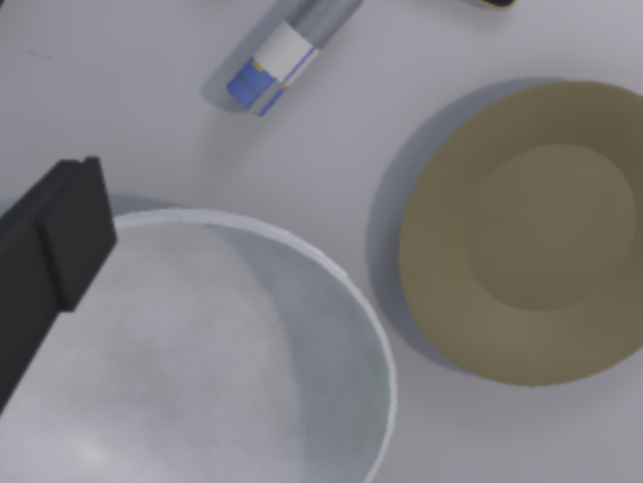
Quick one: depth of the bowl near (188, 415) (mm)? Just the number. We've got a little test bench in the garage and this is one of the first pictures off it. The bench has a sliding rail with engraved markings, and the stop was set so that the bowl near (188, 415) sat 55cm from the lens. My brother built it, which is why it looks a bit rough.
550
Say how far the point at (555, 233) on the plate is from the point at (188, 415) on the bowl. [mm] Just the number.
244
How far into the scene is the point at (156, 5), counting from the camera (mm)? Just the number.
458
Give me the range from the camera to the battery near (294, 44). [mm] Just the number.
447
